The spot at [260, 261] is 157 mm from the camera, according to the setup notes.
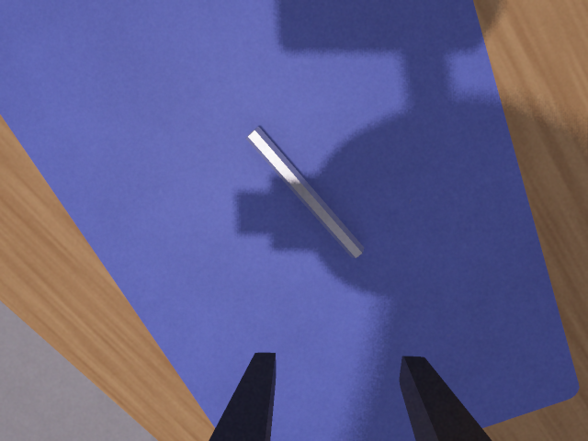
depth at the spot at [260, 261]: 157 mm.
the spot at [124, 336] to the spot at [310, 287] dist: 87 mm.
